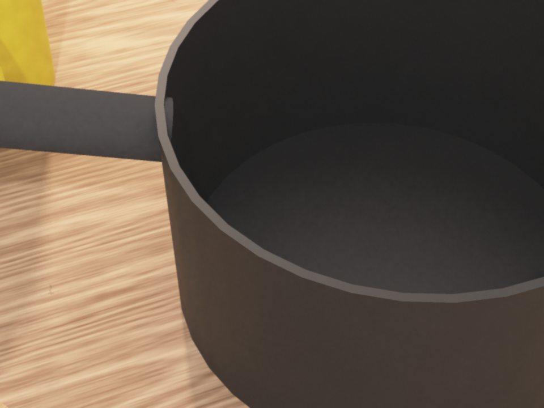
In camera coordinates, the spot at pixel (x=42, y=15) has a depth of 19in.
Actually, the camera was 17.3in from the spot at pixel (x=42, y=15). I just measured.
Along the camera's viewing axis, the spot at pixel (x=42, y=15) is 17.3in out.
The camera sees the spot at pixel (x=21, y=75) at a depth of 17in.
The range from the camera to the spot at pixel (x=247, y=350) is 13.2in.
